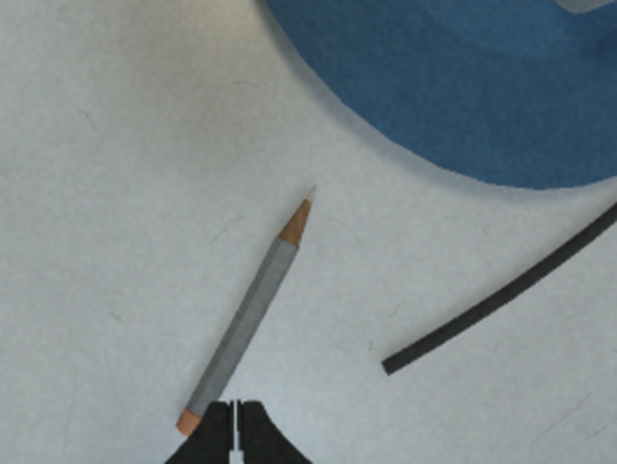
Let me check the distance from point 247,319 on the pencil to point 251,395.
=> 36 mm.
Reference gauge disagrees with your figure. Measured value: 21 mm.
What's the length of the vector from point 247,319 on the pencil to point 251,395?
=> 21 mm.
